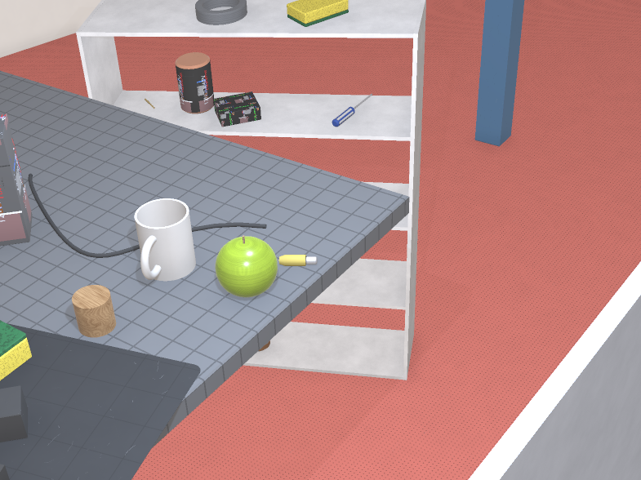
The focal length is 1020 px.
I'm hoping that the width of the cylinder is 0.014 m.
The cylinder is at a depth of 1.182 m.
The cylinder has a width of 0.045 m.
